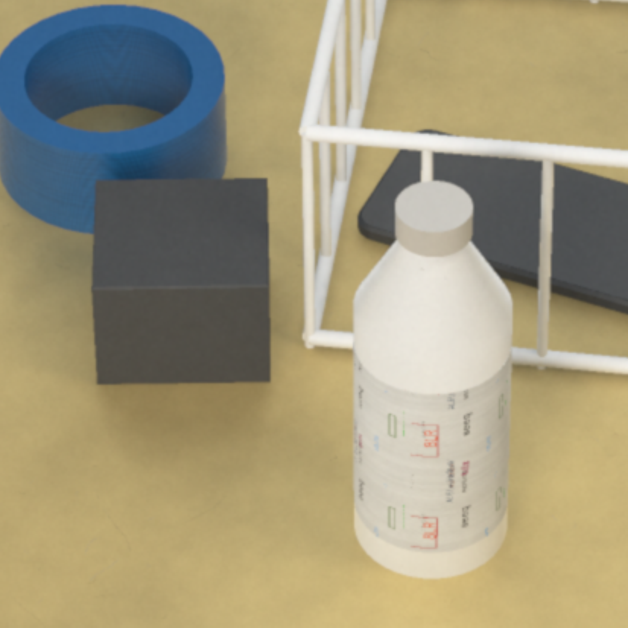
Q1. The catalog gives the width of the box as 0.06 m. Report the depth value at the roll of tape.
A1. 1.59 m

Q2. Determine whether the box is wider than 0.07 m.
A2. no

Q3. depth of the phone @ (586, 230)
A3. 1.53 m

